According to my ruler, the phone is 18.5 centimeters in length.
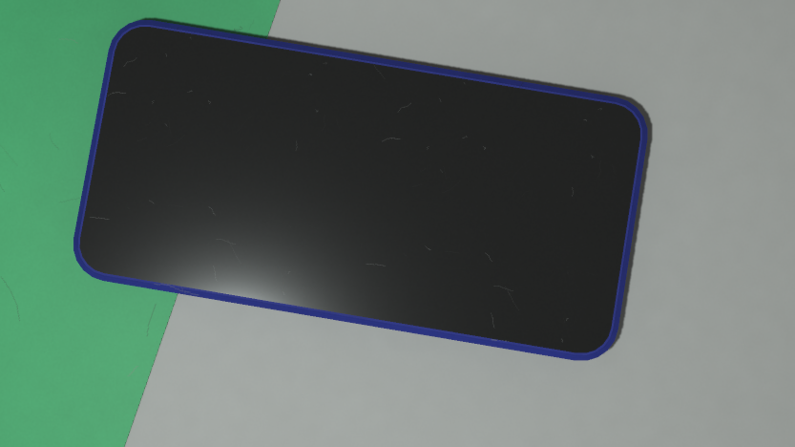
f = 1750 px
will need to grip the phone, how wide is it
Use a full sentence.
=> The physical width of the phone comes out to 8.9 centimeters.
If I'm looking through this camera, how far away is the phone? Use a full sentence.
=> Seen from the camera, the phone lies at a depth of 59.1 centimeters.
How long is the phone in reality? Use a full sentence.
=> The span of the phone along its longest direction is 18.5 centimeters.
